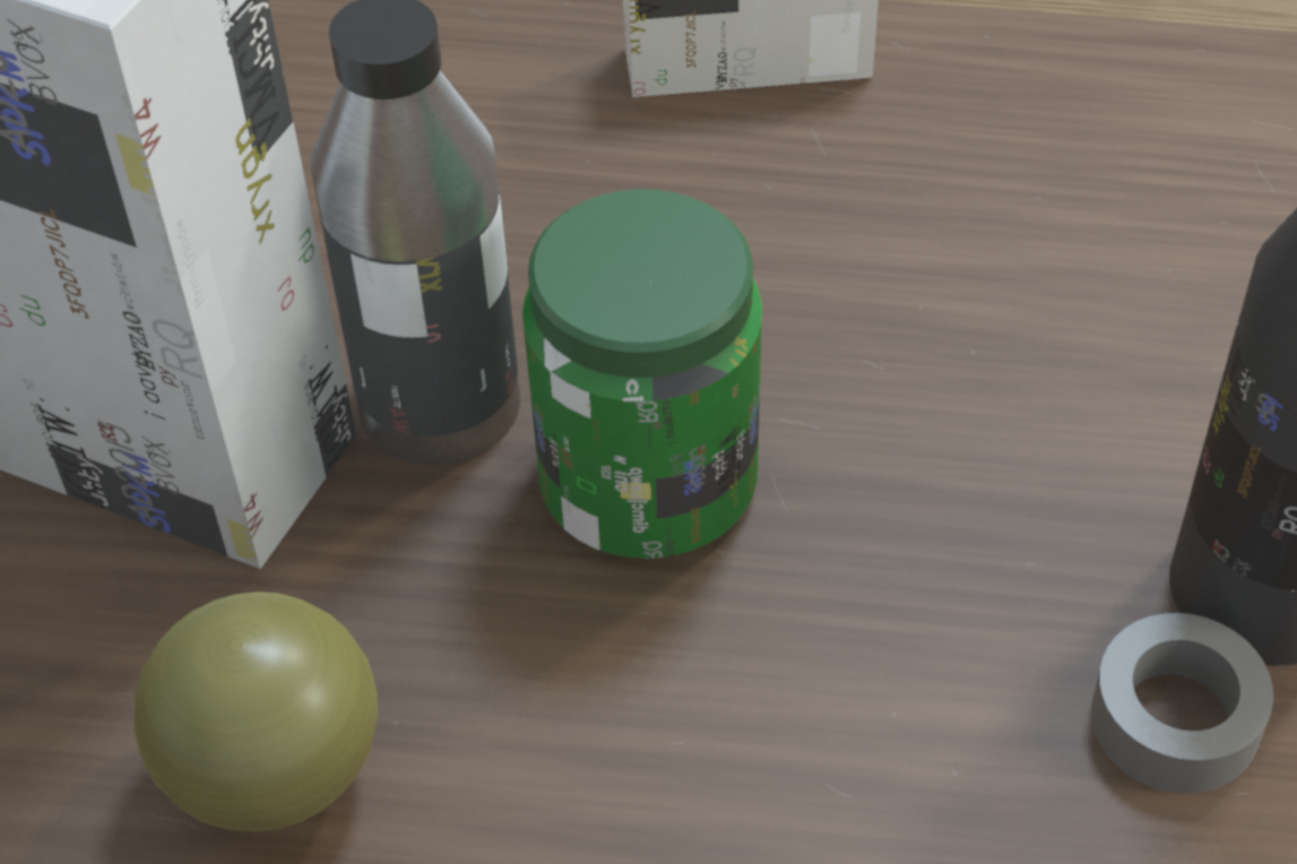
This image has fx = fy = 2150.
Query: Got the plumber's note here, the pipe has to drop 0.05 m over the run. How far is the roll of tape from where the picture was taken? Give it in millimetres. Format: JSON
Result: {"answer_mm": 653}
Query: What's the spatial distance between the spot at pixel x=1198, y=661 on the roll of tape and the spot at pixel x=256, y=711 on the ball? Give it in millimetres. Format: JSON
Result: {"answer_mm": 278}
